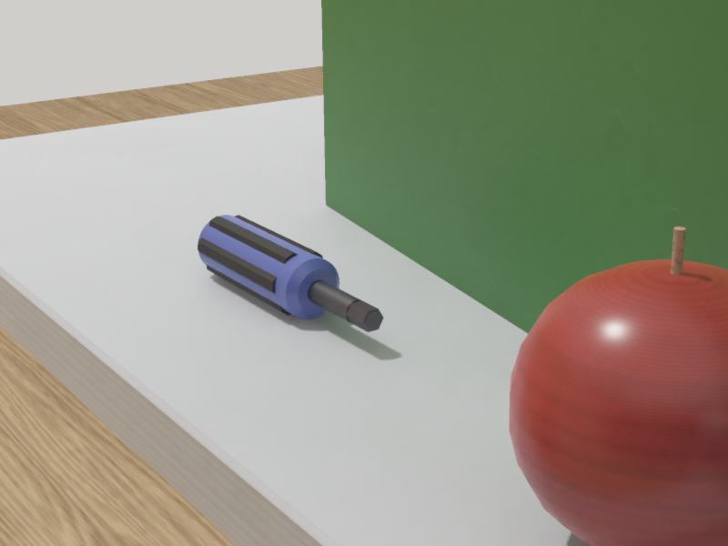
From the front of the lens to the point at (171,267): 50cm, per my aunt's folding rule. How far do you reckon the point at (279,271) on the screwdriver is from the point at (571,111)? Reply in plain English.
I get 11.5cm.
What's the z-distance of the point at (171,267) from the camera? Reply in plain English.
50cm from the camera.
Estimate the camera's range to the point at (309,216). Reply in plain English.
Depth: 56.4cm.
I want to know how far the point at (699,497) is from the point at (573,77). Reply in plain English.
I get 16.2cm.
